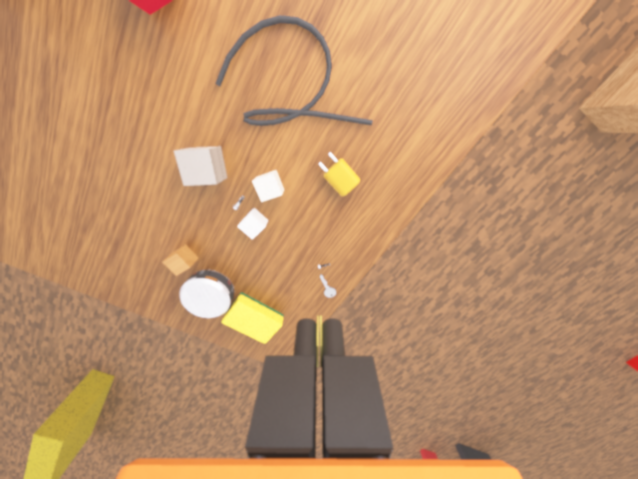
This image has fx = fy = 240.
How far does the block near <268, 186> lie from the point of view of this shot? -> 33 cm
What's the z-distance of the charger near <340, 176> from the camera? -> 33.8 cm
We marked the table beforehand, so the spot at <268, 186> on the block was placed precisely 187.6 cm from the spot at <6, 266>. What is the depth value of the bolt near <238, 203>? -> 38.9 cm
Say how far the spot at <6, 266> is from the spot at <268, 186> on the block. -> 187.6 cm
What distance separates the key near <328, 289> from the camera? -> 47.3 cm
